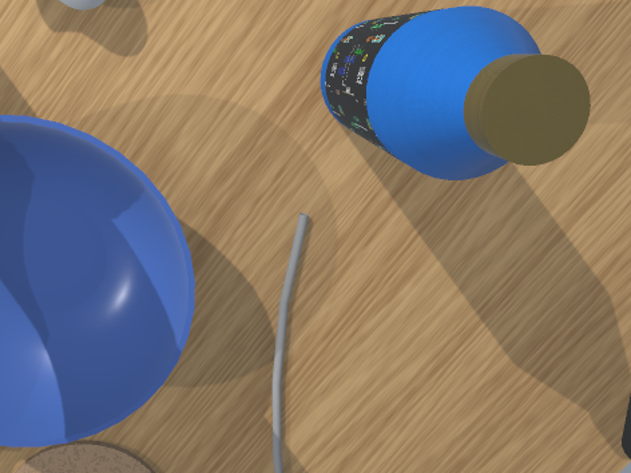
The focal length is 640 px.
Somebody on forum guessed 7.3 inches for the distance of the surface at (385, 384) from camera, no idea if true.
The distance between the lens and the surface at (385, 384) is 15.5 inches.
